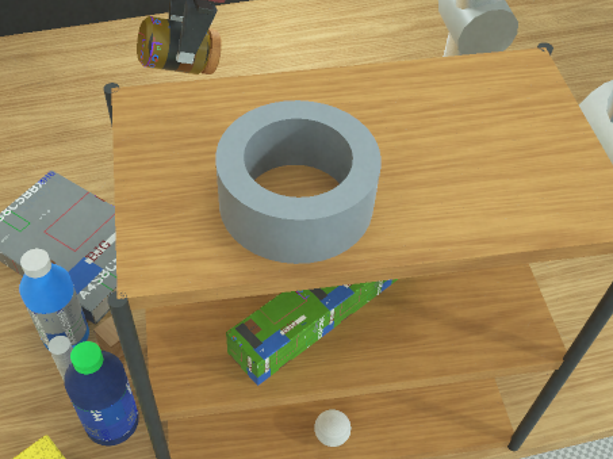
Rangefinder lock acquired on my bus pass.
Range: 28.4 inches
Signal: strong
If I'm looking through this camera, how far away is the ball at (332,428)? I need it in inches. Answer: 31.2 inches
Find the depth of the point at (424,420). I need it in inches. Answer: 33.2 inches
